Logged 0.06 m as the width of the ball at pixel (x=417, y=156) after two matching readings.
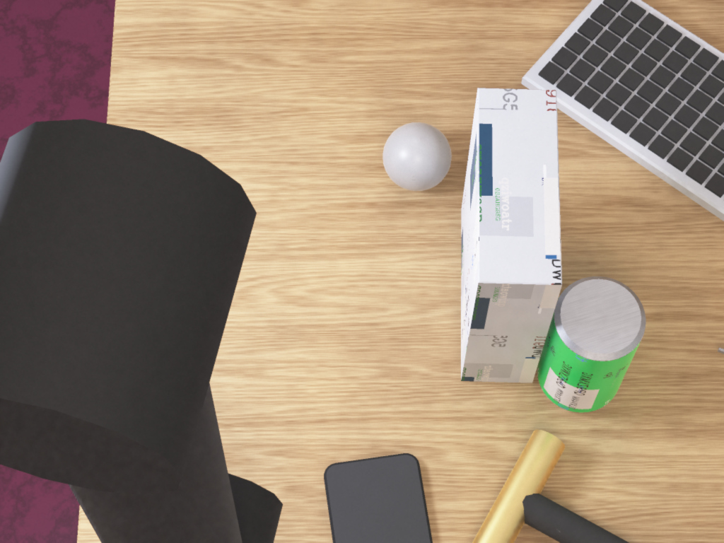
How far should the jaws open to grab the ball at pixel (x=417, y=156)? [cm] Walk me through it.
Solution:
True size = 6.0 cm (your figure)
So the width is 6.0 cm.
